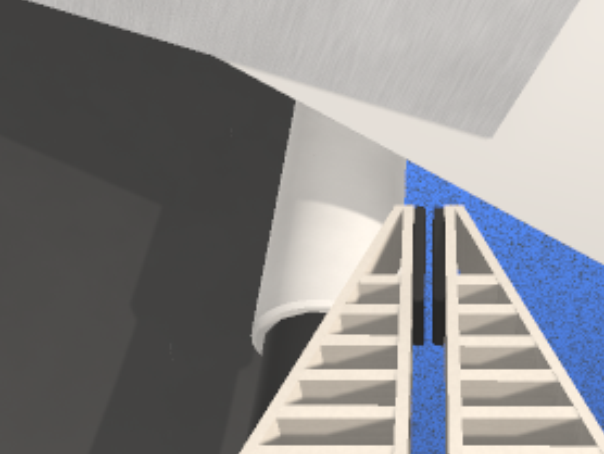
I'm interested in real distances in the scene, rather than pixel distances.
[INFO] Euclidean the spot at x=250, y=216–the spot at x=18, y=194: 18.6cm
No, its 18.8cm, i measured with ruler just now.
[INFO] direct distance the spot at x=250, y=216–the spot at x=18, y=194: 18.8cm
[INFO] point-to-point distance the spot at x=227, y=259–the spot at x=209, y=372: 10cm
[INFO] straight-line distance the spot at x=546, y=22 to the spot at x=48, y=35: 49.6cm
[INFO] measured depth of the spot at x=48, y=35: 69.6cm
